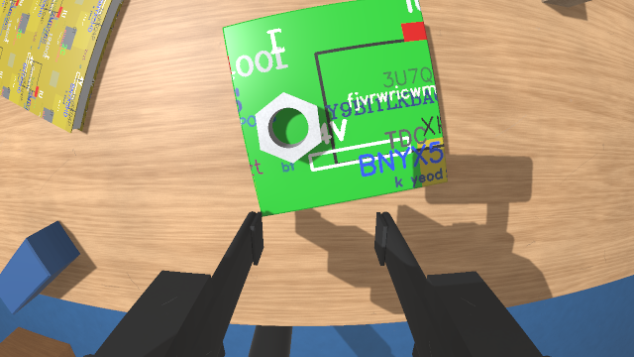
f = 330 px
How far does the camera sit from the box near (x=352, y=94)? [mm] 143 mm
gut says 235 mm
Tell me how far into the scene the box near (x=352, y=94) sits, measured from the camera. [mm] 143 mm
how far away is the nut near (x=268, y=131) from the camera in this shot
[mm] 135 mm
